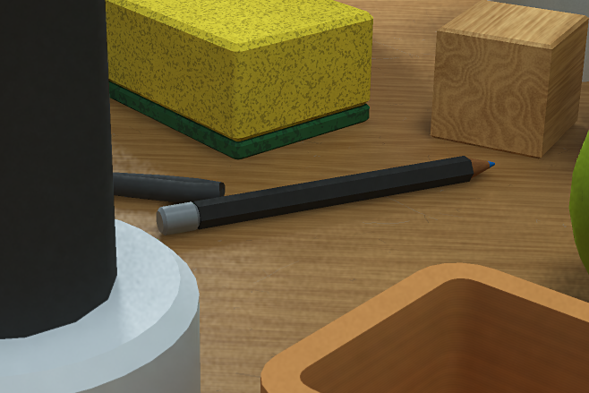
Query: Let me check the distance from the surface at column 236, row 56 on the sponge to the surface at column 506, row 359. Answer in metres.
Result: 0.174 metres
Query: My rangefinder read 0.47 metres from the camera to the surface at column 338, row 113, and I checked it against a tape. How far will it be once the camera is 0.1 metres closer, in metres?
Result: 0.37 metres
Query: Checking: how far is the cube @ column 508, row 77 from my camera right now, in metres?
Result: 0.444 metres
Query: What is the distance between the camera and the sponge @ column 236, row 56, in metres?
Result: 0.431 metres
